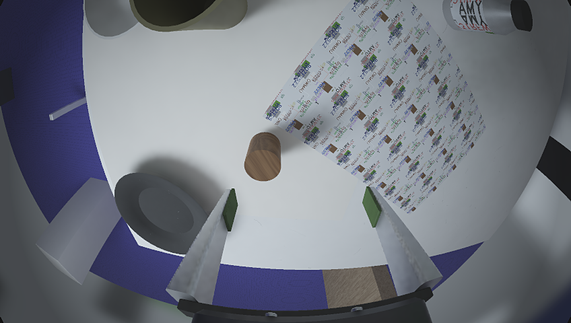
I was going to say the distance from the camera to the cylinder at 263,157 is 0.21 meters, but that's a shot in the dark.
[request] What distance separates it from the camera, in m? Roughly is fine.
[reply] approx. 0.19 meters
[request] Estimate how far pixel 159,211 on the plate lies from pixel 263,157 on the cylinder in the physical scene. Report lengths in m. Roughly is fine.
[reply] approx. 0.22 meters
